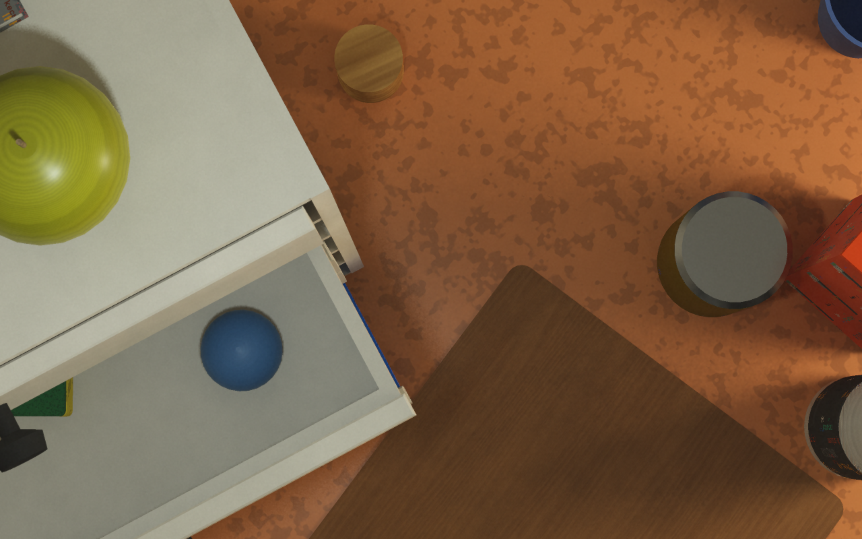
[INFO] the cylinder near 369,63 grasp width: 4.4 cm
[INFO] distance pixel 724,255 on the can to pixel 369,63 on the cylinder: 26.7 cm
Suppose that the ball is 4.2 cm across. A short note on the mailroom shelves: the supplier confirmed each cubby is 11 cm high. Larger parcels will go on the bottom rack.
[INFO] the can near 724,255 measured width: 7.3 cm
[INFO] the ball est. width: 4.2 cm
